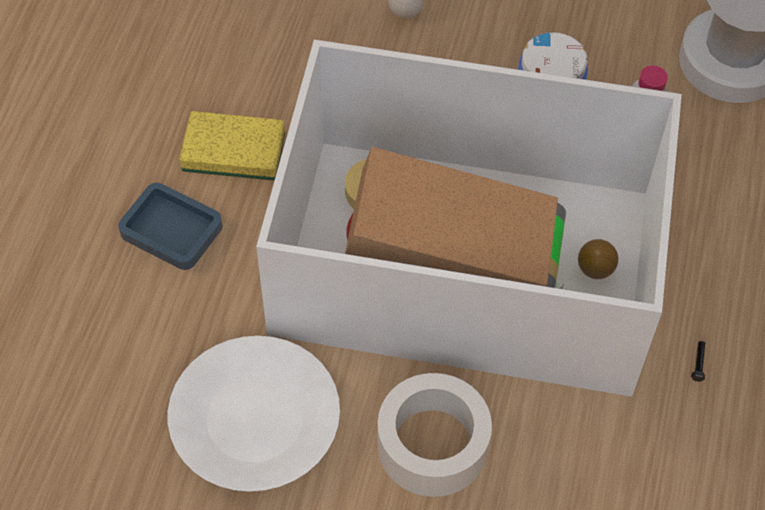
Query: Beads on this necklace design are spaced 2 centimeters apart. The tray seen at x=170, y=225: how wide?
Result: The physical width of the tray seen at x=170, y=225 comes out to 10 centimeters.
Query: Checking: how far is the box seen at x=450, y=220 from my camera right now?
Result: Relative to the camera, the box seen at x=450, y=220 sits at a depth of 135 centimeters.
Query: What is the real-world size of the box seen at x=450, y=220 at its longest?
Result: The true length of the box seen at x=450, y=220, not its pixel size, is 20 centimeters.
